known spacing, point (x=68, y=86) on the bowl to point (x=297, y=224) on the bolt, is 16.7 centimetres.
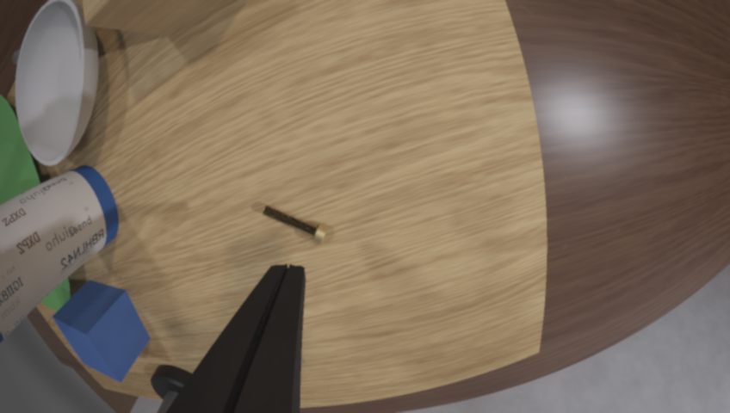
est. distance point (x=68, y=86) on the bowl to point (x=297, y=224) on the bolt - 16.7 centimetres
